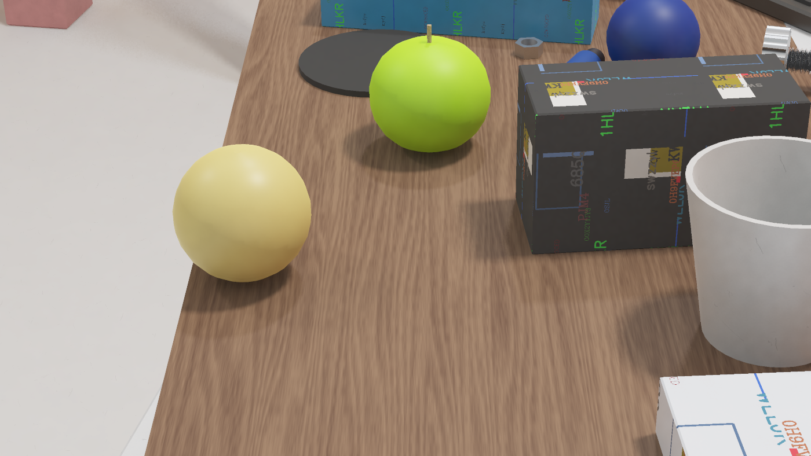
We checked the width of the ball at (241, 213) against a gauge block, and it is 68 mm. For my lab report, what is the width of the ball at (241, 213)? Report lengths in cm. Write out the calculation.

True size = 6.8 cm (your figure)
Answer: 6.8 cm
